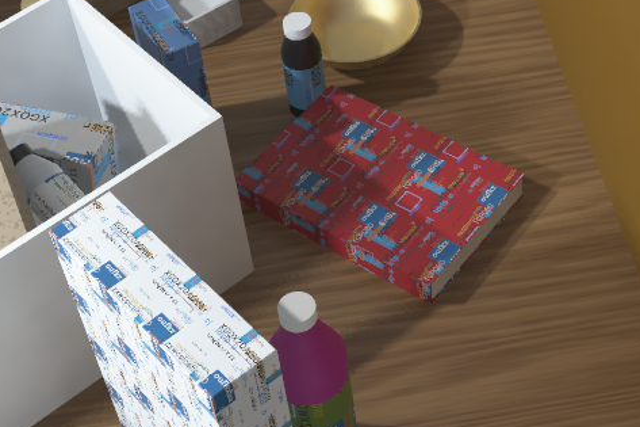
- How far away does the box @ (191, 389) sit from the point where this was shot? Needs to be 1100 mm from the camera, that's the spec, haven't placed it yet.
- approximately 920 mm
